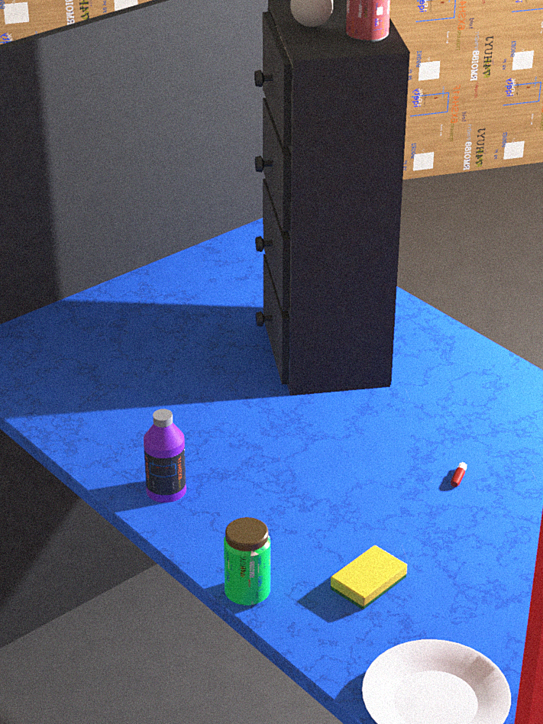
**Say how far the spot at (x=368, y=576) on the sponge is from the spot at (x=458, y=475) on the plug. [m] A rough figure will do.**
0.3 m

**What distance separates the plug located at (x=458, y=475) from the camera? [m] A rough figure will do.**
2.4 m

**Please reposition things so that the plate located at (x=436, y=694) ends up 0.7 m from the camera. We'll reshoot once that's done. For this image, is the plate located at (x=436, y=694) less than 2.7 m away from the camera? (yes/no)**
yes

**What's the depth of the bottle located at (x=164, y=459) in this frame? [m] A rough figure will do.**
2.4 m

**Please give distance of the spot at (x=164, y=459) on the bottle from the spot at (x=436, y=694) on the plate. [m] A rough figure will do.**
0.6 m

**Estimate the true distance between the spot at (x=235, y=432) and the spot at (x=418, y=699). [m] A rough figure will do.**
0.7 m

